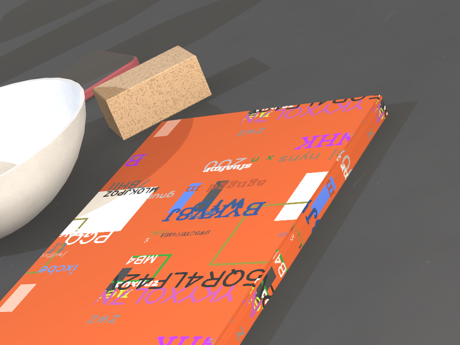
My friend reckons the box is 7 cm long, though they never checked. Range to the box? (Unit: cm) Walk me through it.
Real size ≈ 8.0 cm
Edge pixels: (104, 116), (200, 67)
Size in pixels = √((200 - 104)² + (116 - 67)²) = 108 px
Focal length ≈ 1210 px
Depth = focal length · real size / size in pixels = 1210 · 8.0 / 108 = 89.6 cm
